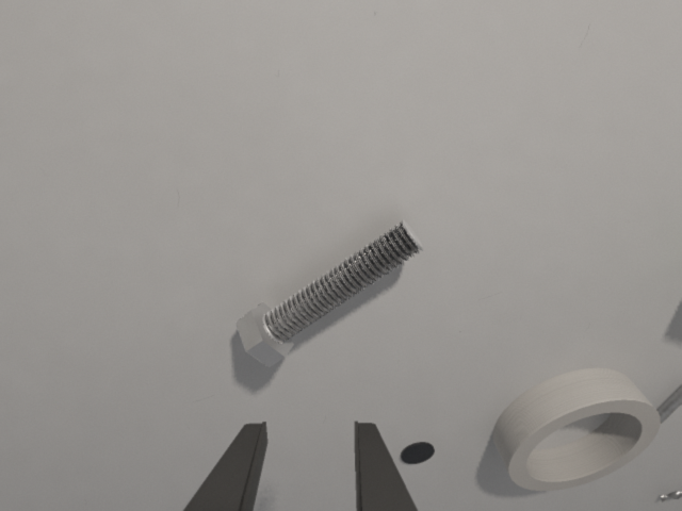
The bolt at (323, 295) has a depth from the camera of 18.4cm.
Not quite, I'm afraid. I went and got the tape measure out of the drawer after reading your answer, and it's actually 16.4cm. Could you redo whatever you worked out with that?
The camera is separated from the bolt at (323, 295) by 16.4cm.
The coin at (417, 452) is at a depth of 26.3cm.
